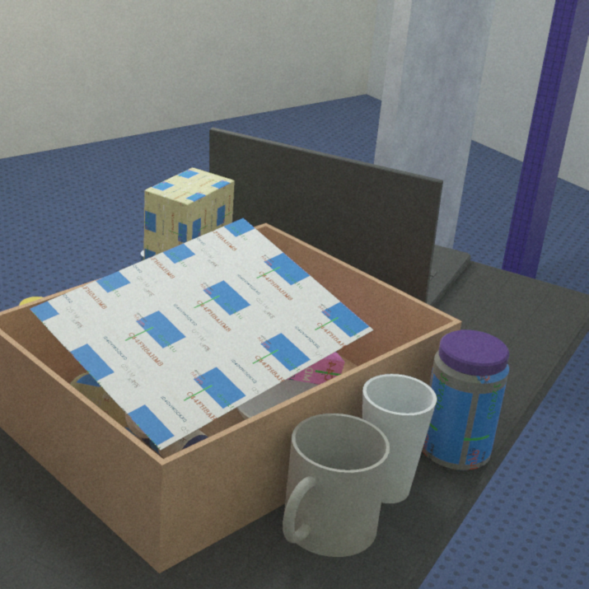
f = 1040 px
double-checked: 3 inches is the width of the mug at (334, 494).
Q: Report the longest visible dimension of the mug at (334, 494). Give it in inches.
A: 4.6 inches
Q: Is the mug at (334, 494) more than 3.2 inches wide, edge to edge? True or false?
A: false
